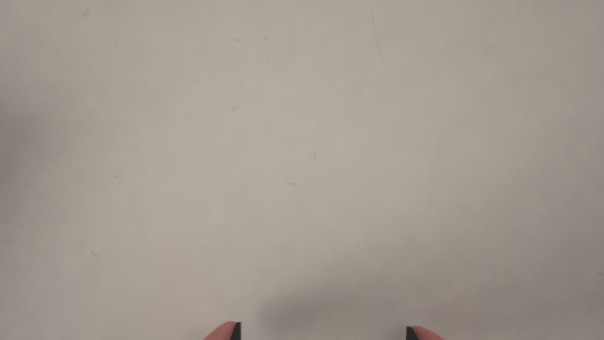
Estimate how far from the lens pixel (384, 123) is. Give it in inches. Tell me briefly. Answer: About 5.5 inches from the camera.
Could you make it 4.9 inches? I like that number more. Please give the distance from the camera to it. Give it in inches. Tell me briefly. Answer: Looks like 5.5 inches.
